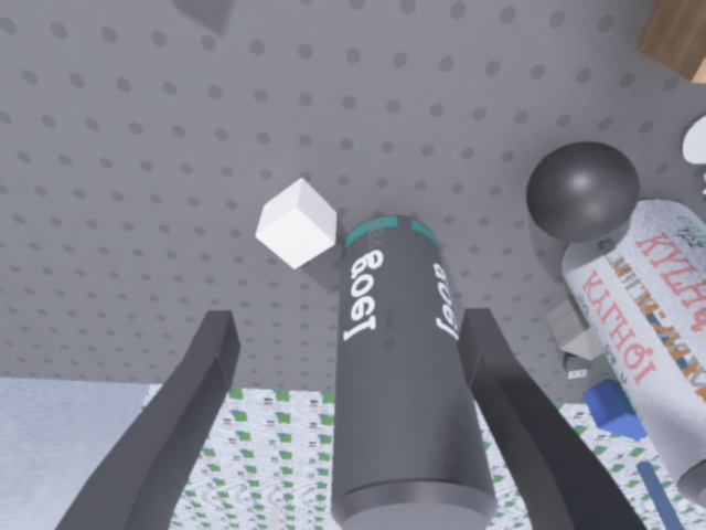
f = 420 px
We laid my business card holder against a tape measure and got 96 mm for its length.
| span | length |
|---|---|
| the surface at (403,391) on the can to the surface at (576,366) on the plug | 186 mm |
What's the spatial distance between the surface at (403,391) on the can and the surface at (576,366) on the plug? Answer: Straight line: 186 mm.
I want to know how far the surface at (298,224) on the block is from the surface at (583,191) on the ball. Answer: I get 104 mm.
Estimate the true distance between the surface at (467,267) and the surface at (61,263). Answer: It comes to 207 mm.
